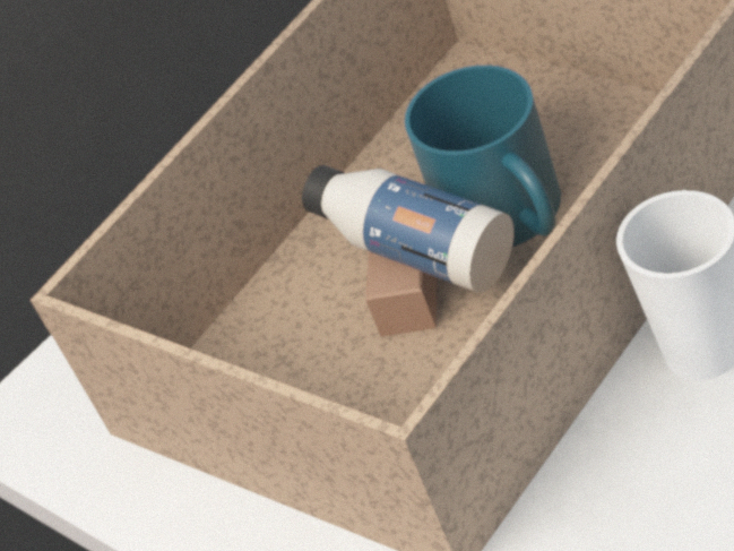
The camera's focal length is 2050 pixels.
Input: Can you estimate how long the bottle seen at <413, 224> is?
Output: Around 13.1 cm long.
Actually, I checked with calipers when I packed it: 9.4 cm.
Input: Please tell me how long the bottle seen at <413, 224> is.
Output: 9.4 cm end to end.
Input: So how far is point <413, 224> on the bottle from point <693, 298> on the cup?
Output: 13.1 cm
